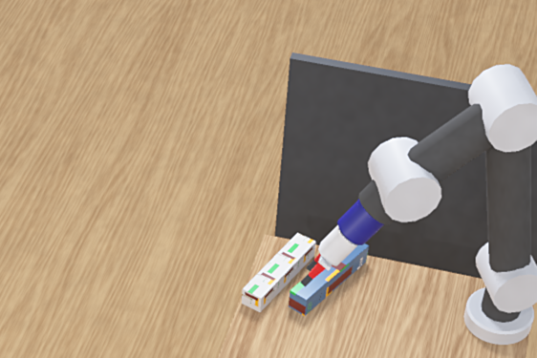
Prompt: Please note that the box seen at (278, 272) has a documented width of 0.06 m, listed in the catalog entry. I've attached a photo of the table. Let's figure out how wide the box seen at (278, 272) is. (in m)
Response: 0.06

